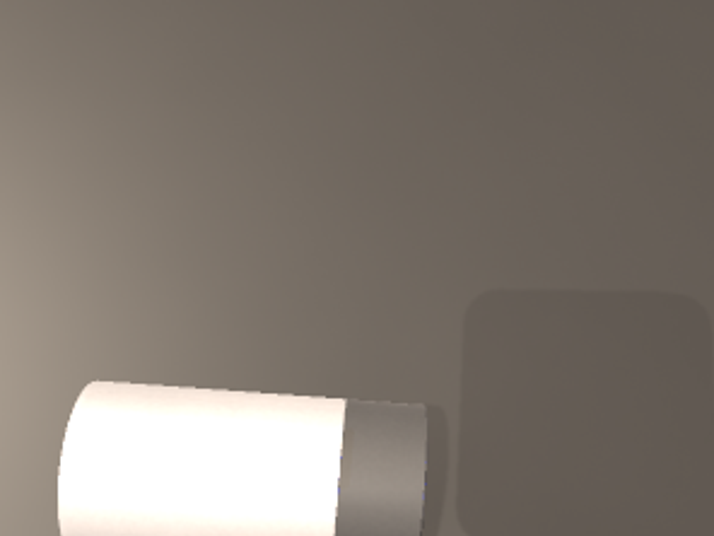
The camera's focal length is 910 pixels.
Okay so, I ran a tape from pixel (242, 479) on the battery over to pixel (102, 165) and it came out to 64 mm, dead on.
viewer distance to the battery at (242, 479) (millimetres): 104
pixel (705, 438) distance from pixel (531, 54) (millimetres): 73
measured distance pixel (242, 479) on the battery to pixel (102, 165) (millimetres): 64
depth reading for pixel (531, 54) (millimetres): 161
